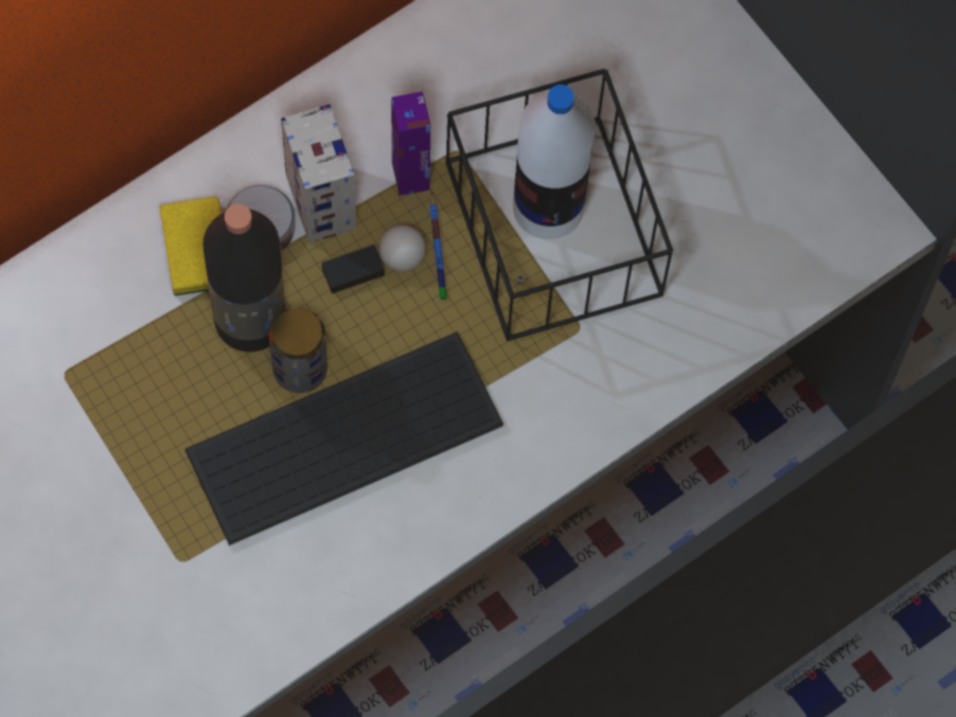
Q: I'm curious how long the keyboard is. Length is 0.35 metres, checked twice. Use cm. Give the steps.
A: Physical size = 35.0 cm (from the question)
There's nothing to calculate: the length is 35.0 cm.
